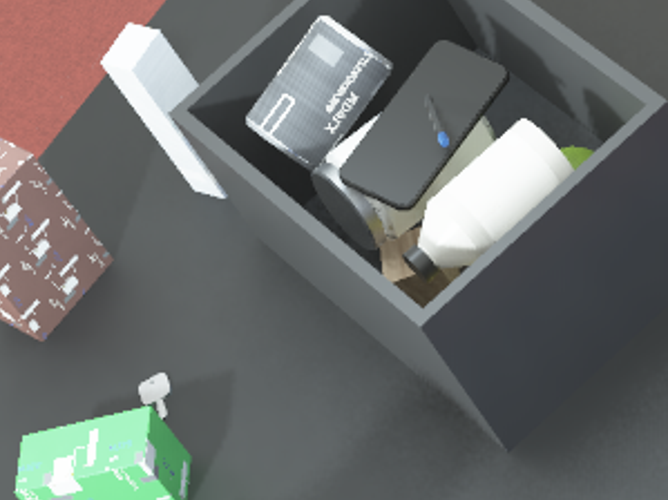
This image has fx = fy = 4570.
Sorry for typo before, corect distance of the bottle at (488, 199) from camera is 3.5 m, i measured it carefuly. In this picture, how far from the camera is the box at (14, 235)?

3.76 m

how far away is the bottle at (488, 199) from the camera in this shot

3.5 m

